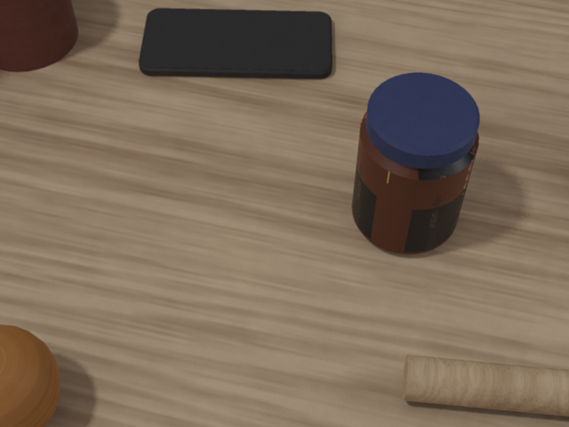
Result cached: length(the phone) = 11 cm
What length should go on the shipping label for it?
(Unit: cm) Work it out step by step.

Actual size = 11.0 cm (your figure)
There's nothing to calculate: the length is 11.0 cm.
